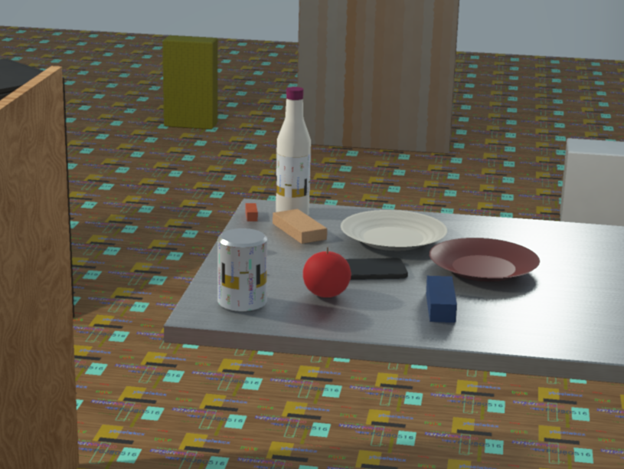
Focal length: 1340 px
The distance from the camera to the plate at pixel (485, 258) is 7.3 ft.
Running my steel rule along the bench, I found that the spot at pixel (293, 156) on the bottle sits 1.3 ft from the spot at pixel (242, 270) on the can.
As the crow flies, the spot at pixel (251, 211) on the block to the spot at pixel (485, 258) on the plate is 1.3 ft.
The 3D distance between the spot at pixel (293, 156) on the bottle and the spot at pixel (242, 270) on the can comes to 1.3 ft.
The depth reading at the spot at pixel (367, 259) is 6.6 ft.
